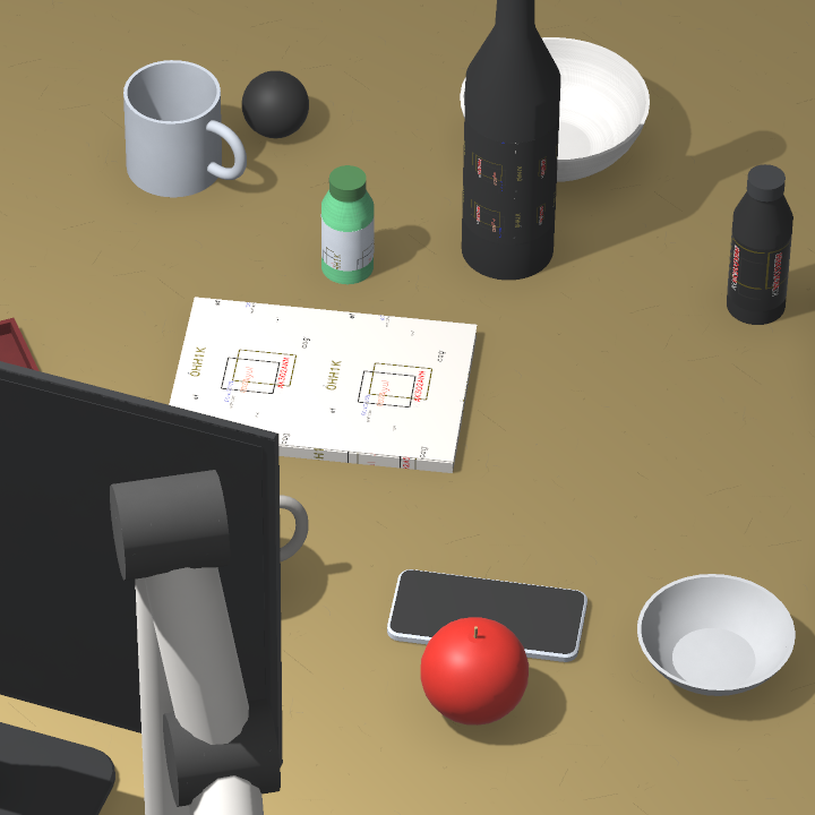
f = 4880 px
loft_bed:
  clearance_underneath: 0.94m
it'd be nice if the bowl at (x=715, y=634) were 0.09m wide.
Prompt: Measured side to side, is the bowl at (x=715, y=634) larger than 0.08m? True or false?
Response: true

